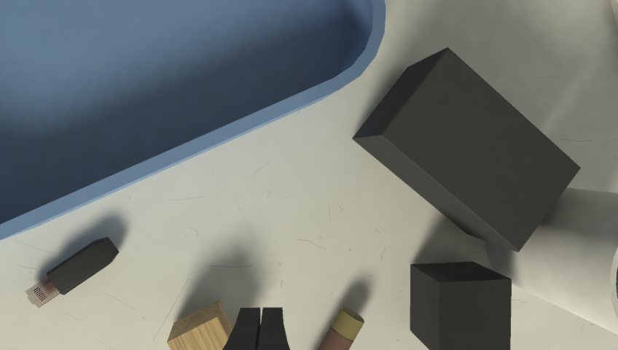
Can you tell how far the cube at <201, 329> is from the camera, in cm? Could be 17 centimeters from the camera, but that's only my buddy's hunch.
24.8 cm
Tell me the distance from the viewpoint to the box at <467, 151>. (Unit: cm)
23.8 cm
